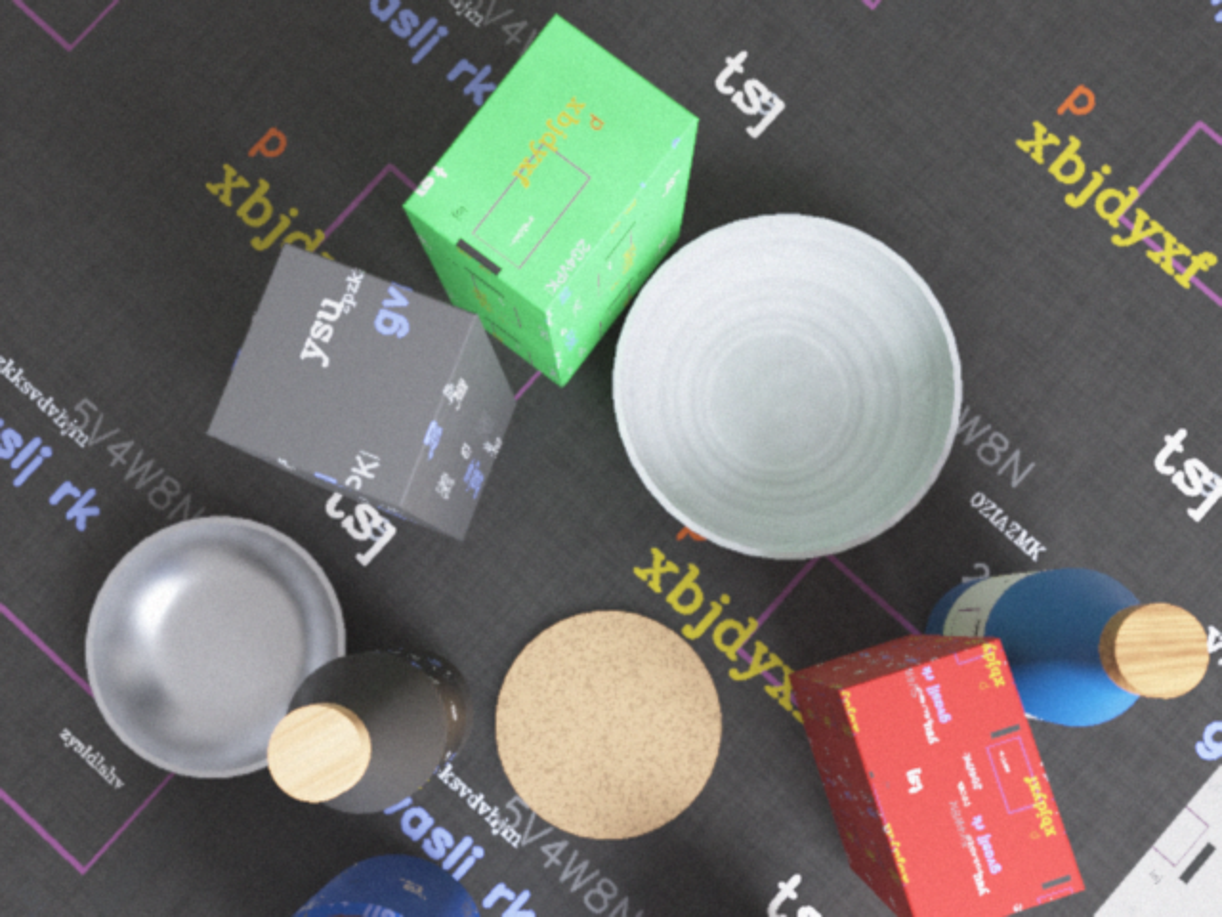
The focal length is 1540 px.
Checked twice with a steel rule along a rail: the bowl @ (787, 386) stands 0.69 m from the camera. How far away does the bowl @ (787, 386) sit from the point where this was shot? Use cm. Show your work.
Distance: about 69.0 cm, as given
No estimate is needed, so the answer is 69.0 cm.
